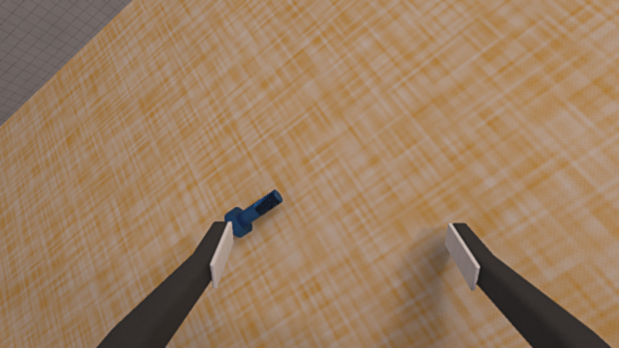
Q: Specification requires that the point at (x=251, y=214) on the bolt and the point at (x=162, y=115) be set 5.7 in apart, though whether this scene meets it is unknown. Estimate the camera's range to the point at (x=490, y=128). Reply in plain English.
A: 6.6 in or so.
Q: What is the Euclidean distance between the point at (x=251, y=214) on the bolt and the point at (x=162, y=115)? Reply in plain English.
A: They're about 4.1 in apart.
